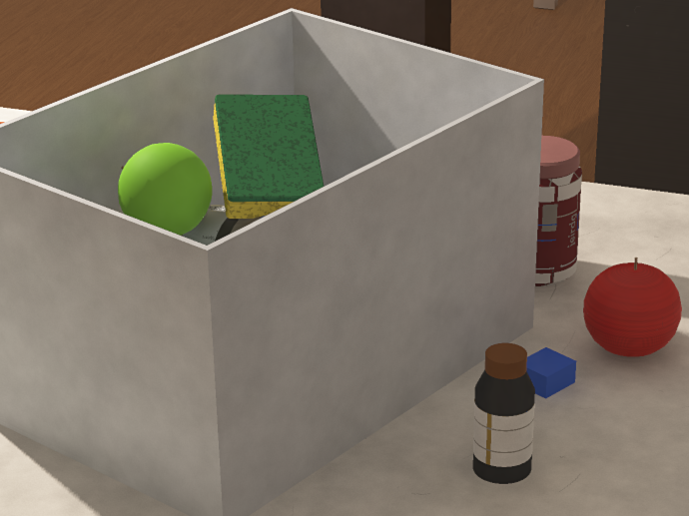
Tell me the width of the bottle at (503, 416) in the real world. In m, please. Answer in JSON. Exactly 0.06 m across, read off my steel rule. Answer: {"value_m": 0.06}
